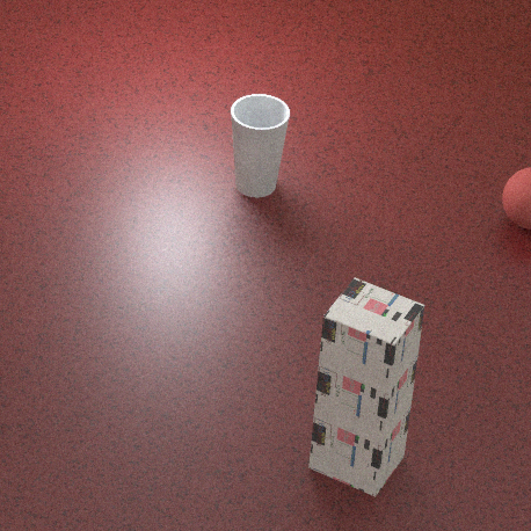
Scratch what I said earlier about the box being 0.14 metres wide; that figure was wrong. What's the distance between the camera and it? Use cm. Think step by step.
Actual size ≈ 10.0 cm
Edges: (318, 381), (412, 394)
Size in the image = √((412 - 318)² + (394 - 381)²) = 95 px
Focal length ≈ 2110 px
Depth = focal length × actual size / size in the image = 2110 × 10.0 / 95 = 222.1 cm
